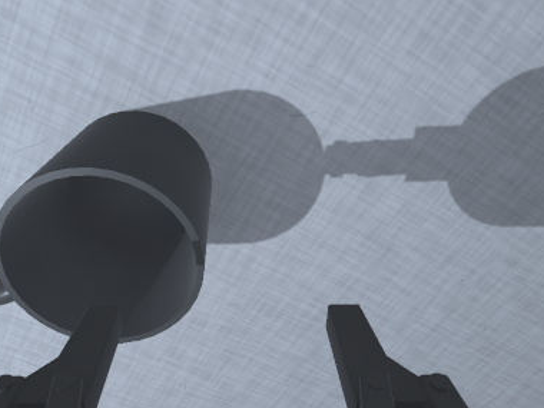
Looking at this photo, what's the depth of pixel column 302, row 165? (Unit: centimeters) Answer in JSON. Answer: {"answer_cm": 23.4}
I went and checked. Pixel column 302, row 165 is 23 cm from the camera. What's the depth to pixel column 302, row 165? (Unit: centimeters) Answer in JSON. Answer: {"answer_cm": 23}
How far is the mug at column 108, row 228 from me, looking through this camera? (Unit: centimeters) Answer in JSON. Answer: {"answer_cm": 23.1}
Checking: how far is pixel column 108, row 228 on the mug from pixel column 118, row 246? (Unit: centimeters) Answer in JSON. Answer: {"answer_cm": 1.3}
